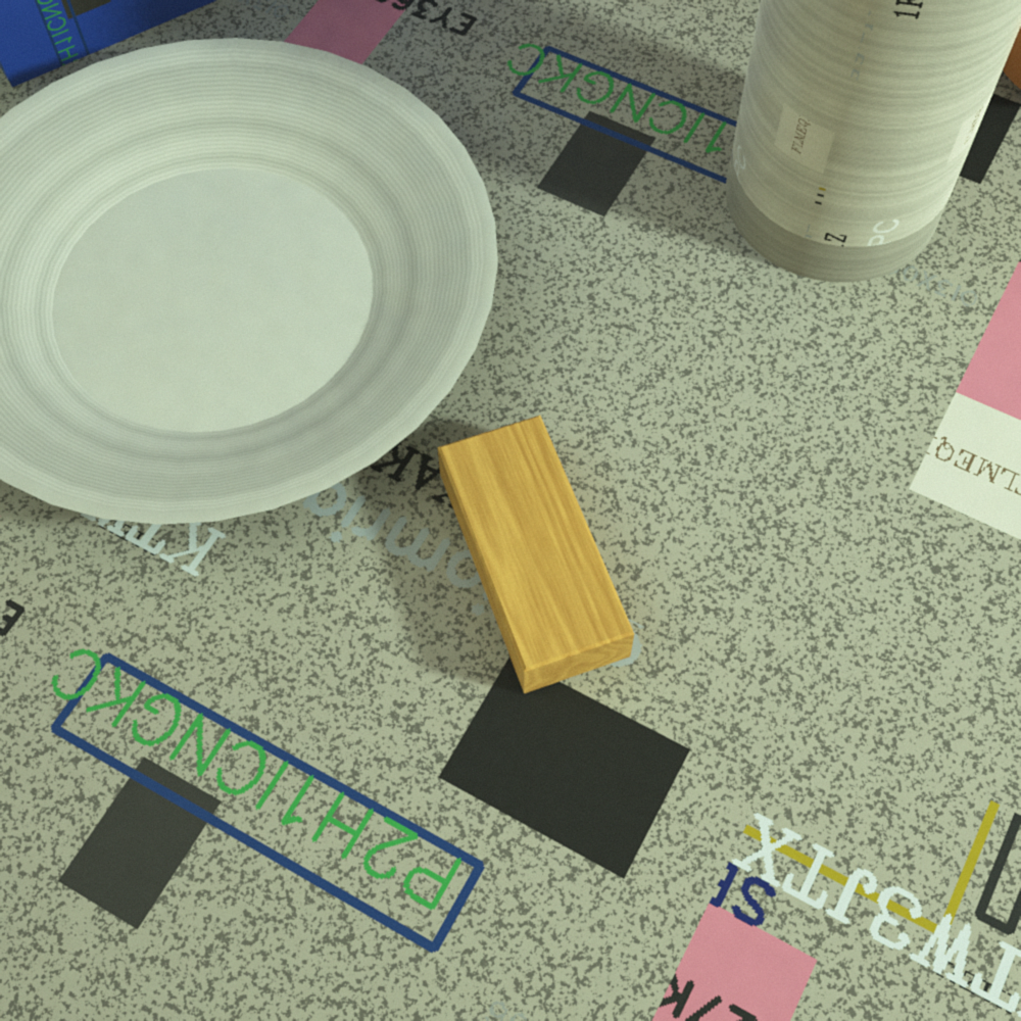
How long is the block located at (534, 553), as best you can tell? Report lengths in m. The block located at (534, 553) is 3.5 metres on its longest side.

3.5 metres can't be right. It looks like about 0.06 metres.

